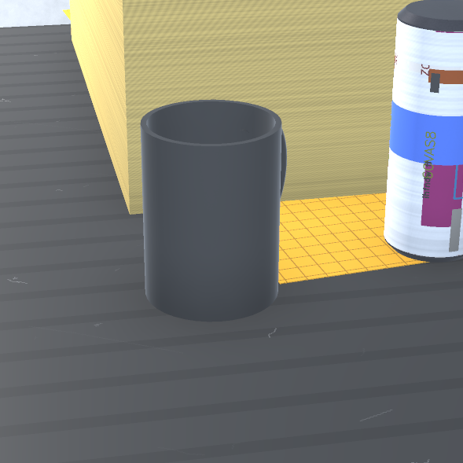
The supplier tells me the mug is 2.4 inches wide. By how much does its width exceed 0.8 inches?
1.6 inches

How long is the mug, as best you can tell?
~4.1 inches

